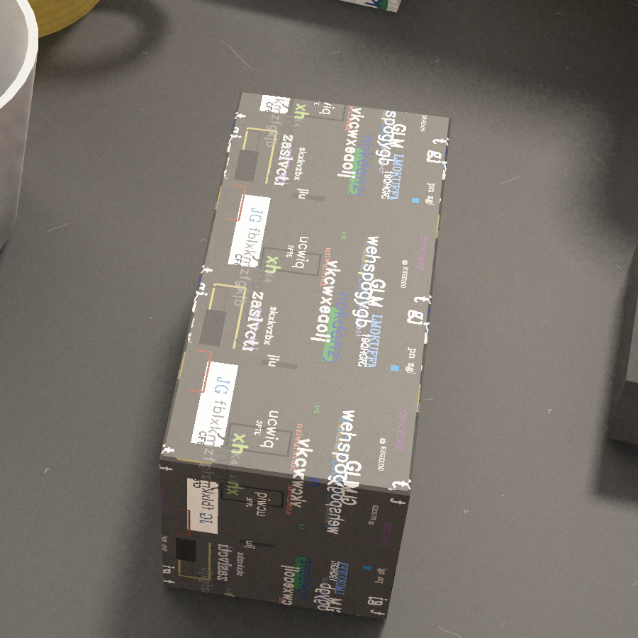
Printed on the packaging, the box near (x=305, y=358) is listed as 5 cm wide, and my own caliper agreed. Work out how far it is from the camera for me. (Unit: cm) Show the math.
Actual size = 5.0 cm (given)
Edge pixels: (186, 339), (423, 369)
Size in pixels = sqrt((423 - 186)^2 + (369 - 339)^2) = 239 px
Focal length: about 1680 px
Distance from the camera = focal length * actual size / size in pixels = 1680 * 5.0 / 239 = 35.1 cm
